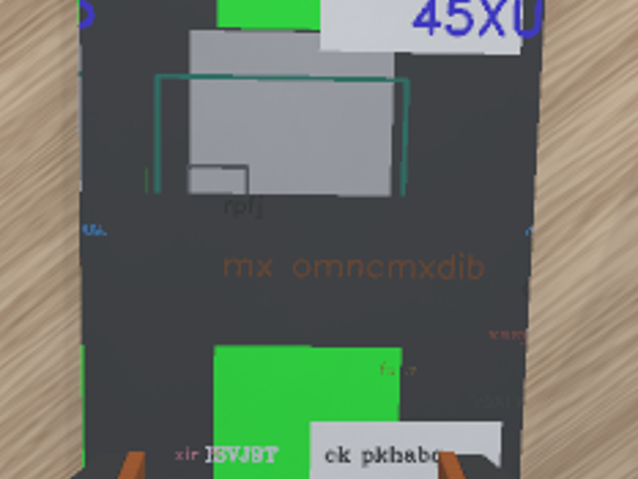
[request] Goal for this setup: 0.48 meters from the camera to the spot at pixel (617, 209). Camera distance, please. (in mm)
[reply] The depth is 353mm.
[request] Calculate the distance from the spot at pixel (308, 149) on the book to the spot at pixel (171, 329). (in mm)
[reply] I'd say 83mm.
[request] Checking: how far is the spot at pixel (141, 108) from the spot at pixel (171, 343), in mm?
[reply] About 87mm apart.
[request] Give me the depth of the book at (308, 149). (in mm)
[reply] Somewhere near 321mm.
